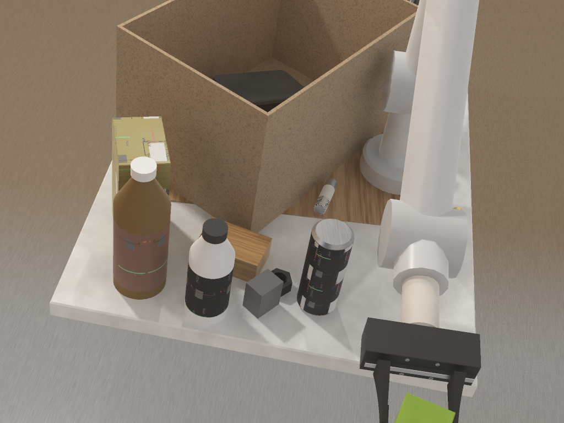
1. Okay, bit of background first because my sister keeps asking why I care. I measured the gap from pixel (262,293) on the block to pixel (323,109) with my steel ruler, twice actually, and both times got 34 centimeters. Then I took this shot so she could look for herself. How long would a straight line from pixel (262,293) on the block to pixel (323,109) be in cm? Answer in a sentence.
The 3D distance between pixel (262,293) on the block and pixel (323,109) comes to 34cm.
